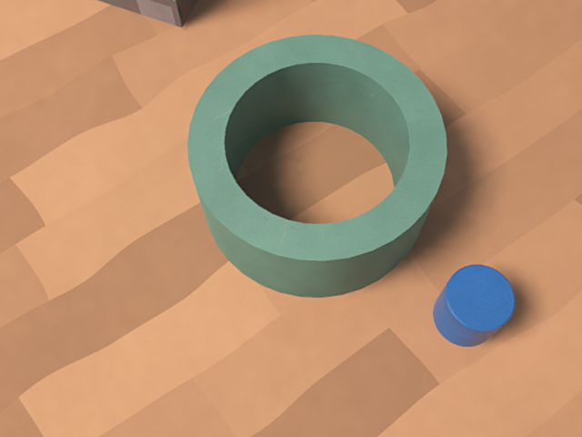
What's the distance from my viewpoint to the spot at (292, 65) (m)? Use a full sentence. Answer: Along the camera's viewing axis, the spot at (292, 65) is 0.288 m out.
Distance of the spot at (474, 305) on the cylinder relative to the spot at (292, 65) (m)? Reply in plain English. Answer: Straight-line distance, the spot at (474, 305) on the cylinder to the spot at (292, 65): 0.126 m.
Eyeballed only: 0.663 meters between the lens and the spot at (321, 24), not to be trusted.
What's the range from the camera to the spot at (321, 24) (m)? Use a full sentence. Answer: The spot at (321, 24) is at a depth of 0.357 m.
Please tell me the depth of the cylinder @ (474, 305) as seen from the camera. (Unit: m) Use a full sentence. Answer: The range from the camera to the cylinder @ (474, 305) is 0.263 m.
